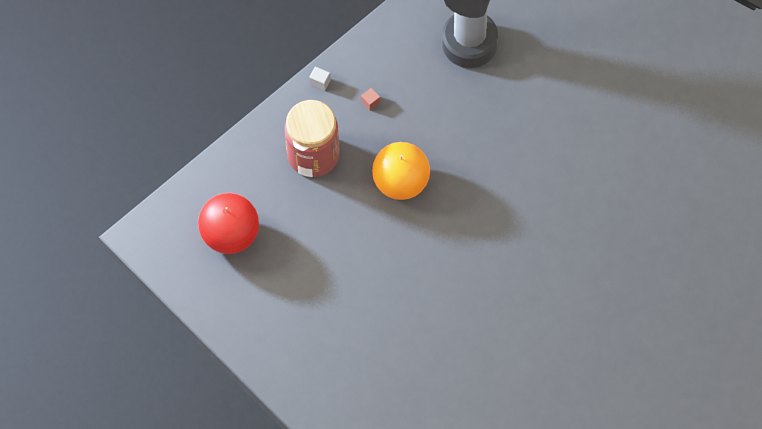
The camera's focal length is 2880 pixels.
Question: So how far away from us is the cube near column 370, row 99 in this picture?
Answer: ~3.98 metres

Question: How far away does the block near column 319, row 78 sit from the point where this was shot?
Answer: ~3.99 metres

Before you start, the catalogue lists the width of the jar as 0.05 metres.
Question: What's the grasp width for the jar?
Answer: 0.05 metres

